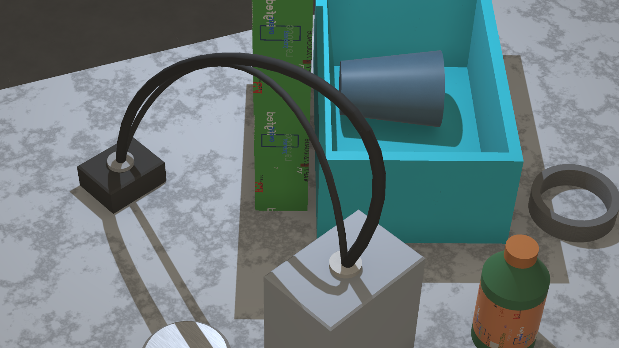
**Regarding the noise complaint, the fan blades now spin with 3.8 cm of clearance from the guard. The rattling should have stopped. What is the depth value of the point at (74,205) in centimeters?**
Approximately 128.7 cm.

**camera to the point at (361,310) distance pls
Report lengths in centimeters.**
Its depth is about 101.7 cm.

